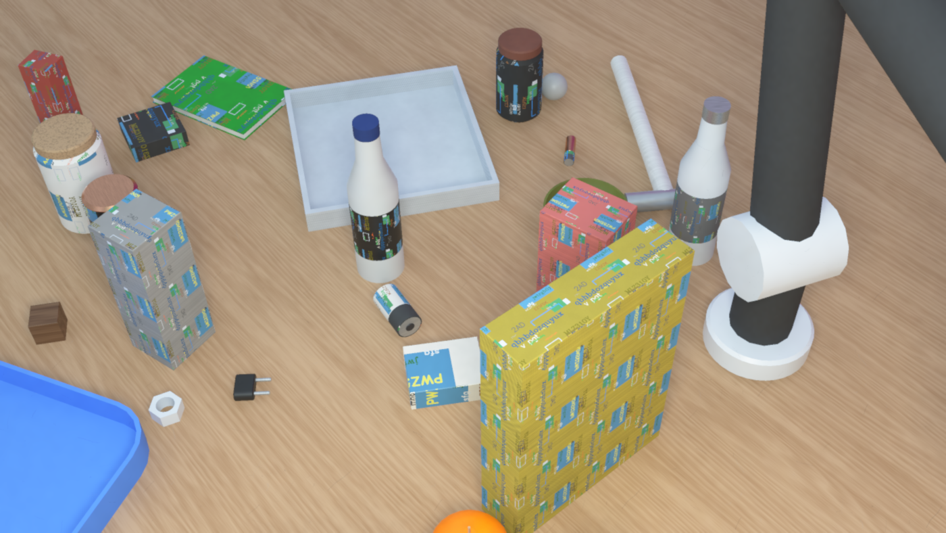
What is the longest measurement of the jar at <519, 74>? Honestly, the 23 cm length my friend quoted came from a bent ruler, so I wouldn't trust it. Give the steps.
Distance ≈ 151.4 cm
Opposite edges: (519, 28), (519, 122)
Size in pixels = 122 − 28 = 94 px
Focal length ≈ 1080 px
Physical size = distance × size in pixels ÷ focal length = 151.4 × 94 ÷ 1080 = 13.2 cm
